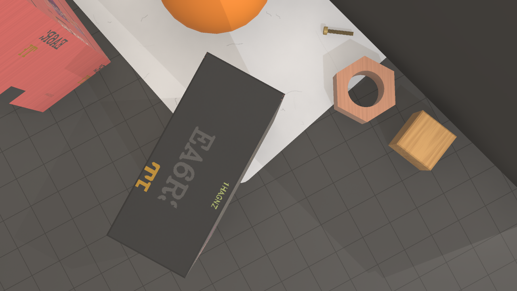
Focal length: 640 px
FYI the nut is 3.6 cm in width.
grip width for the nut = 3.6 cm.
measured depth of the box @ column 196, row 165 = 21.1 cm.
